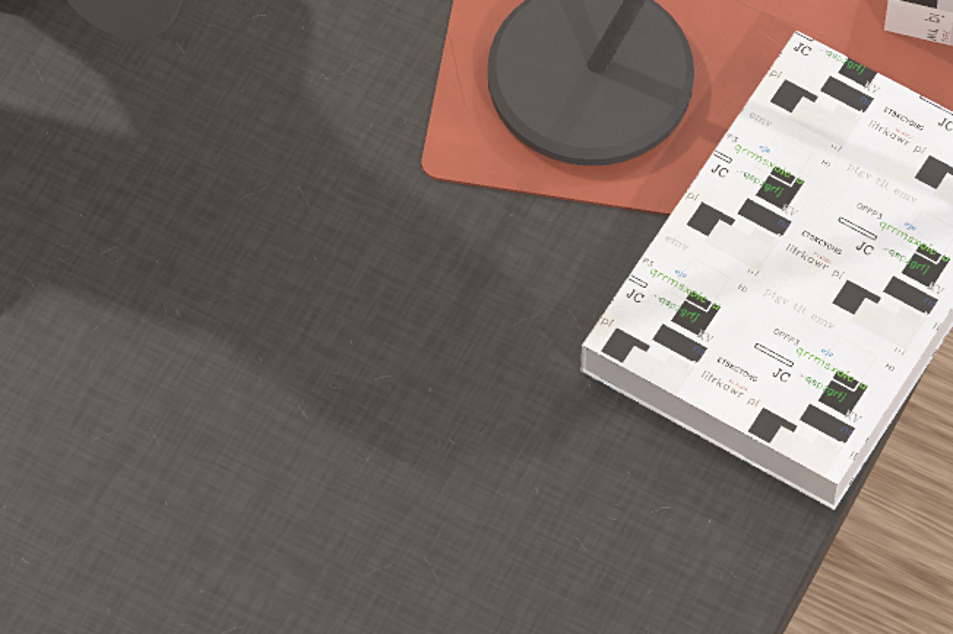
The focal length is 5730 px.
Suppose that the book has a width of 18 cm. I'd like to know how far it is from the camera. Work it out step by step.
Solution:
Real size = 18.0 cm (as stated)
Endpoints: (691, 187), (939, 346)
Apparent size = sqrt((939 - 691)^2 + (346 - 187)^2) = 295 px
Distance from the camera = focal length * real size / apparent size = 5730 * 18.0 / 295 = 349.6 cm
